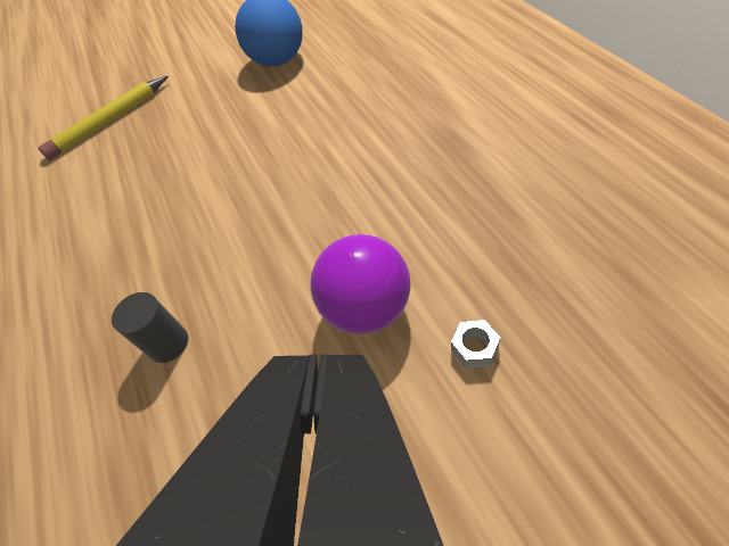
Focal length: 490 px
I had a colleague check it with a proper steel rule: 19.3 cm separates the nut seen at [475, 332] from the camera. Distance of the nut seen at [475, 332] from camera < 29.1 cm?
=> yes
